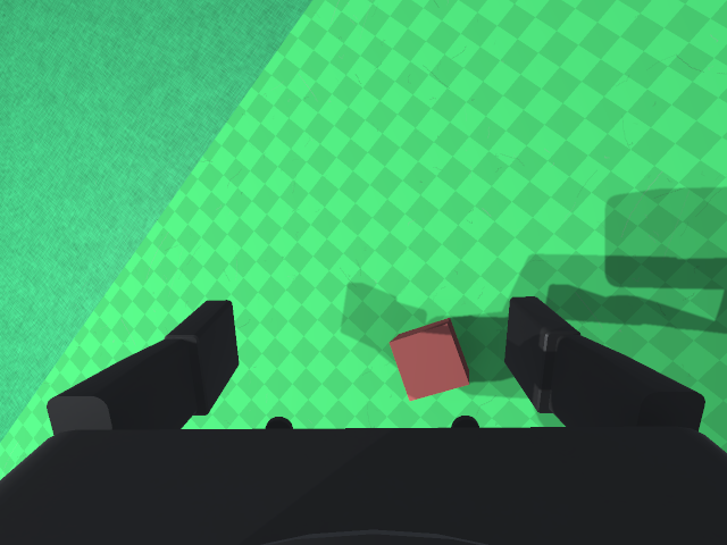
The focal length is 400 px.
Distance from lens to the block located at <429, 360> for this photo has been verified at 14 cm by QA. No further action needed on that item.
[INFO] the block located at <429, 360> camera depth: 14 cm.
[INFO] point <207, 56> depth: 89.3 cm.
